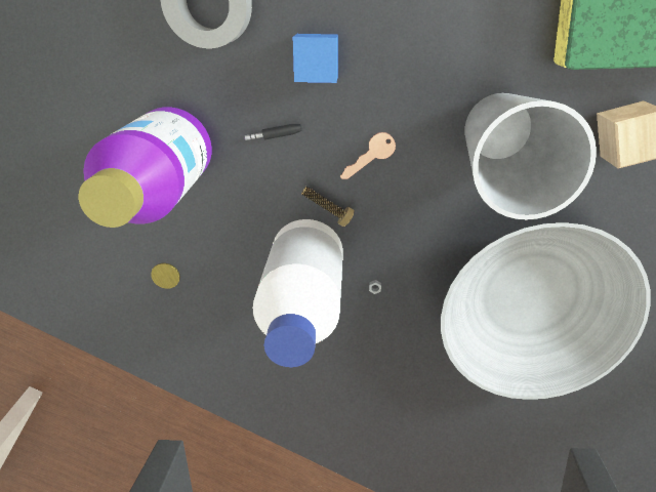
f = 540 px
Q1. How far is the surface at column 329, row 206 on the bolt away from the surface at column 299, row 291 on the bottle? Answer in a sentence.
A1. The distance from the surface at column 329, row 206 on the bolt to the surface at column 299, row 291 on the bottle is 9.3 cm.

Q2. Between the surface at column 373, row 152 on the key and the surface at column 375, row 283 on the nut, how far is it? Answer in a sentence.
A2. From the surface at column 375, row 283 on the nut to the surface at column 373, row 152 on the key it is 10.9 cm.

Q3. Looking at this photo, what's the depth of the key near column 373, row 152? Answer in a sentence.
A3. The depth at the key near column 373, row 152 is 39.6 cm.

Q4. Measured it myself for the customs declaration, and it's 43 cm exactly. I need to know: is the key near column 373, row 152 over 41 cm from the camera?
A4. yes

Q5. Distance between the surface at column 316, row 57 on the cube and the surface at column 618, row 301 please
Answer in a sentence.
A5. Taking depth into account, the surface at column 316, row 57 on the cube and the surface at column 618, row 301 are 32.6 cm apart.

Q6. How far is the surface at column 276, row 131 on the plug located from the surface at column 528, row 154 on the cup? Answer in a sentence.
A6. Measured point to point, the surface at column 276, row 131 on the plug and the surface at column 528, row 154 on the cup are 19.6 cm apart.

